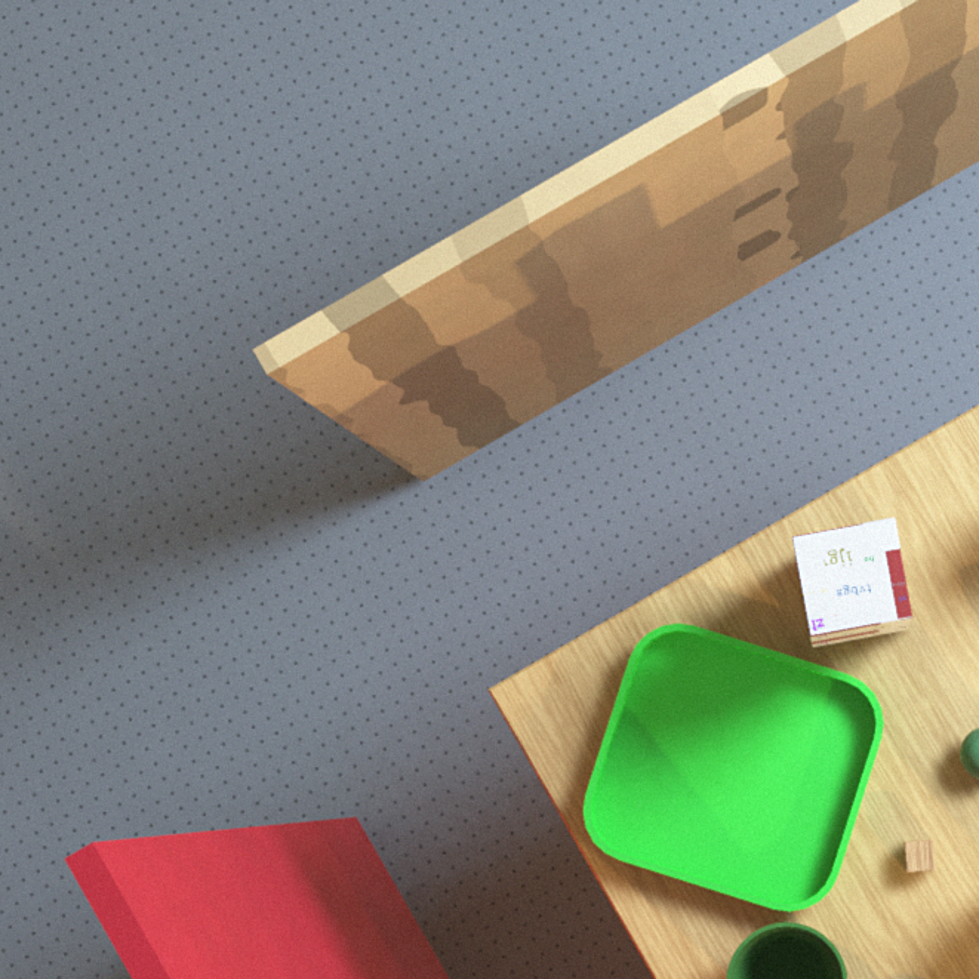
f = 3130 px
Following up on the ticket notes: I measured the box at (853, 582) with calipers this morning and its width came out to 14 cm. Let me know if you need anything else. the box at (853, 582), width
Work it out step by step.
Real span ~ 14.0 cm (given)
There's nothing to calculate: the width is 14.0 cm.
